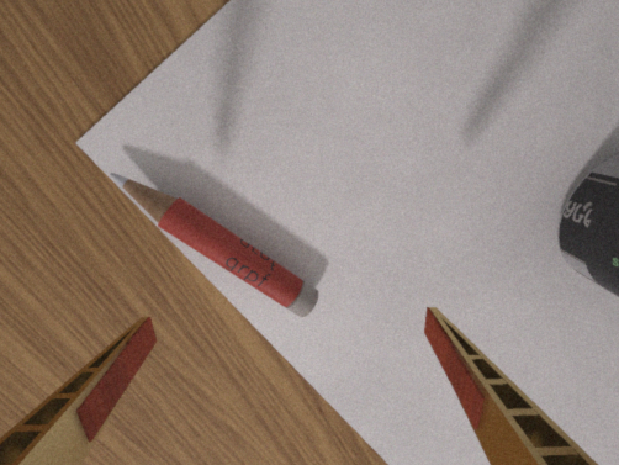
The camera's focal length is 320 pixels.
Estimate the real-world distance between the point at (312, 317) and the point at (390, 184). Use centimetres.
around 9 cm
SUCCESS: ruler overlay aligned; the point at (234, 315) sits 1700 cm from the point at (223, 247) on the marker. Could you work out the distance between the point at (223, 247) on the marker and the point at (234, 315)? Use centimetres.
It looks closer to 6 cm, so I'd double-check that 1700 cm.
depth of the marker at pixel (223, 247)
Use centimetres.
around 15 cm
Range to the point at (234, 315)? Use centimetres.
around 19 cm
